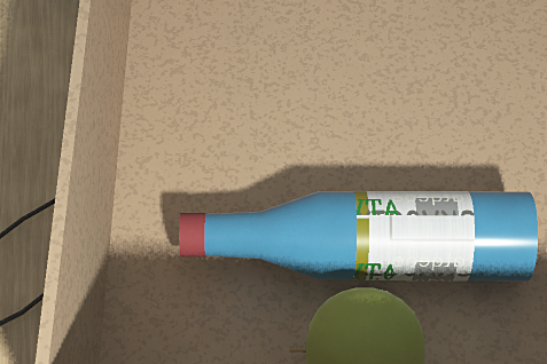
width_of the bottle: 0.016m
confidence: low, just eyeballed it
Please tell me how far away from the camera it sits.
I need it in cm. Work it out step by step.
Actual size ≈ 5.8 cm
Edge pixels: (358, 191), (358, 279)
Size in pixels = 279 - 191 = 88 px
Focal length ≈ 1160 px
Distance = focal length * actual size / size in pixels = 1160 * 5.8 / 88 = 76.5 cm
